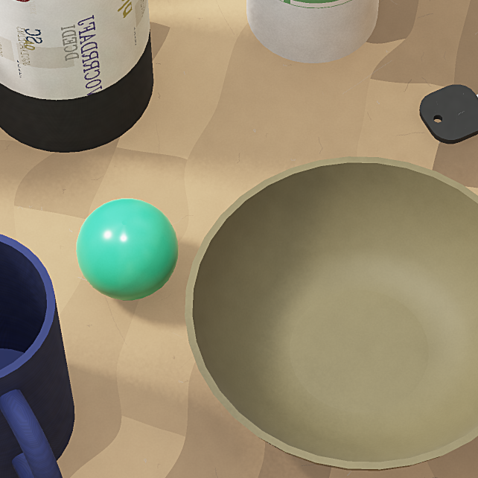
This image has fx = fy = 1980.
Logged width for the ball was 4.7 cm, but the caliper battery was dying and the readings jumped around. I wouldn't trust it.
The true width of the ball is 4.1 cm.
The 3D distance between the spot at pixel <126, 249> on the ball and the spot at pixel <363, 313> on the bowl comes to 10.3 cm.
